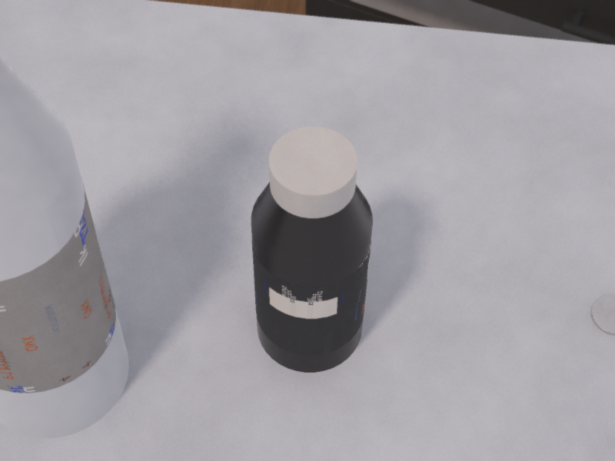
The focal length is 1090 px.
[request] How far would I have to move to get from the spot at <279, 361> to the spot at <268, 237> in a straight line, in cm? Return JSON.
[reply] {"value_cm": 8.2}
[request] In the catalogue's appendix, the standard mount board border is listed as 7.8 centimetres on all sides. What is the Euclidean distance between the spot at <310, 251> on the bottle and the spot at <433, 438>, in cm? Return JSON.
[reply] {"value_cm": 10.4}
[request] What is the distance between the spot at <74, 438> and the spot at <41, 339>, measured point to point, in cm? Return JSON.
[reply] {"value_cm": 7.6}
